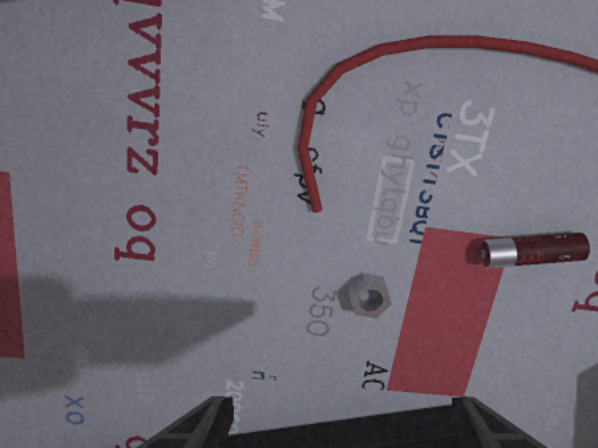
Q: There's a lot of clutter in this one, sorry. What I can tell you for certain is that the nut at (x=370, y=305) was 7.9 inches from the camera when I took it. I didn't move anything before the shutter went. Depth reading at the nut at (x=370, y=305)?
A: 7.9 inches
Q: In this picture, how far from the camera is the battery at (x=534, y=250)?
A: 7.1 inches
